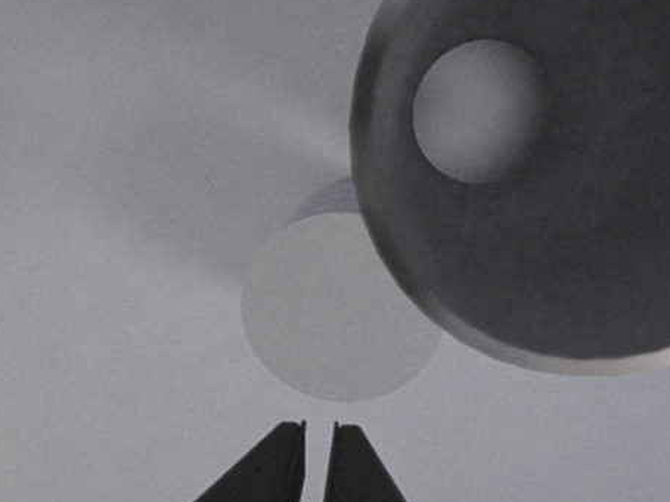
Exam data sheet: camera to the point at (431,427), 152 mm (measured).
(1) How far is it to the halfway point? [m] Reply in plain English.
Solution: It works out to 0.076 m.
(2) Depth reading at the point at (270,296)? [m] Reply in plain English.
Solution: The camera is separated from the point at (270,296) by 0.104 m.
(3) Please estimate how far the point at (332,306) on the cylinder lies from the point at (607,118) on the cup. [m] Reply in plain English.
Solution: As the crow flies, the point at (332,306) on the cylinder to the point at (607,118) on the cup is 0.067 m.
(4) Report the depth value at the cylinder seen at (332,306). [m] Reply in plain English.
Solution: The z-distance from the camera to the cylinder seen at (332,306) is 0.103 m.
